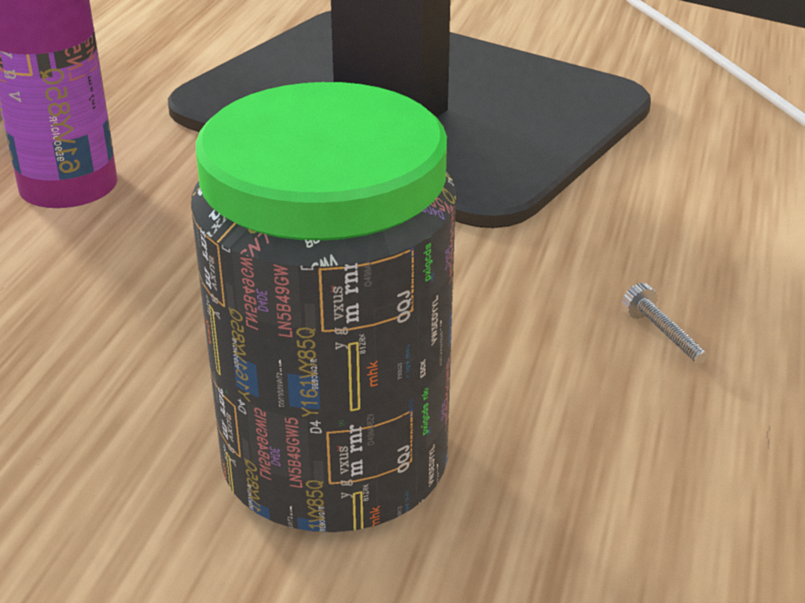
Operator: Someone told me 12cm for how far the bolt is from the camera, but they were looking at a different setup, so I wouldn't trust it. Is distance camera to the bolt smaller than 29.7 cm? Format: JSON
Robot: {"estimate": false}
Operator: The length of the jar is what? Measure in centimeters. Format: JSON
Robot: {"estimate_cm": 14.1}
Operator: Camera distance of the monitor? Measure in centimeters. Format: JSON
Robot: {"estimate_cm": 62}
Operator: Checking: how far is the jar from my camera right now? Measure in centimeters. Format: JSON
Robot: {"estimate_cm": 32.6}
